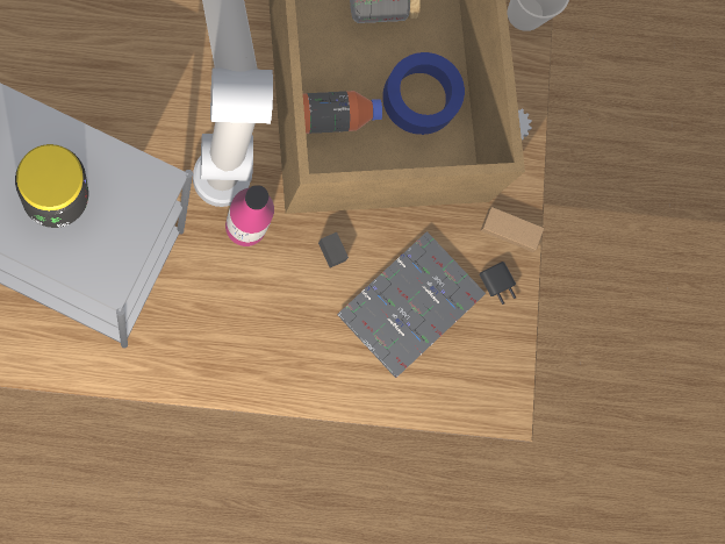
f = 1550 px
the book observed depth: 2.23 meters
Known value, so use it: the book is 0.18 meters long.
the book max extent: 0.18 meters
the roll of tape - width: 0.12 meters
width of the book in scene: 0.12 meters
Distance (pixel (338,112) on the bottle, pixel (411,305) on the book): 0.3 meters
